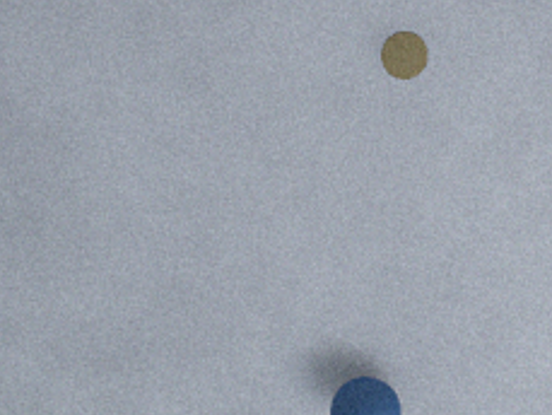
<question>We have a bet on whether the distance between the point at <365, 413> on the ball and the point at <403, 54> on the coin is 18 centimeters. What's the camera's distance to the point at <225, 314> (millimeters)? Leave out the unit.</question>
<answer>425</answer>
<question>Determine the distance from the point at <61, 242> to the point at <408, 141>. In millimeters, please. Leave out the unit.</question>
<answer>198</answer>
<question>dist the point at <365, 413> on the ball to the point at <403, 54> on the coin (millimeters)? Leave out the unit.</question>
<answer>197</answer>
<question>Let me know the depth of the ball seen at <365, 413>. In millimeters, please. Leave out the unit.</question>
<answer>398</answer>
